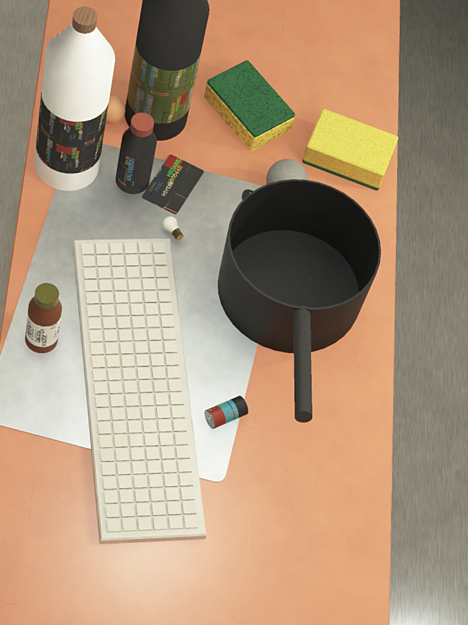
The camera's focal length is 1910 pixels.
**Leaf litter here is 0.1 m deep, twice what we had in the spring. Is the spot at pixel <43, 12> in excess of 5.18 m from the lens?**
Nope.

